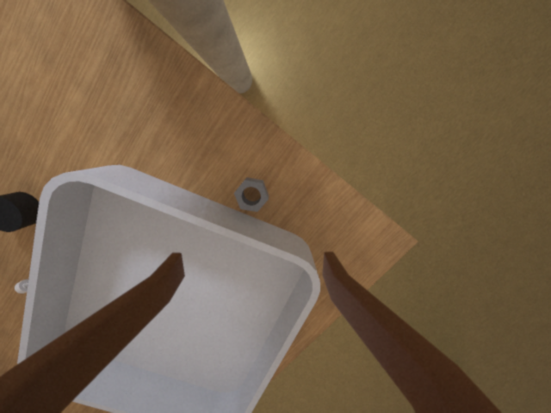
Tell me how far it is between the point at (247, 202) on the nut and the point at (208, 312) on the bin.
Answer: 16.5 cm
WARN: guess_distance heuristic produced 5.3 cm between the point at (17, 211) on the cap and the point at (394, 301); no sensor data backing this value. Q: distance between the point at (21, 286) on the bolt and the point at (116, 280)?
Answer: 11.1 cm
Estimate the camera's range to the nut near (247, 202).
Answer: 24.8 cm
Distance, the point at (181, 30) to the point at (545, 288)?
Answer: 164 cm
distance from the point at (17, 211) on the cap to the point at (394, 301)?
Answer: 122.3 cm
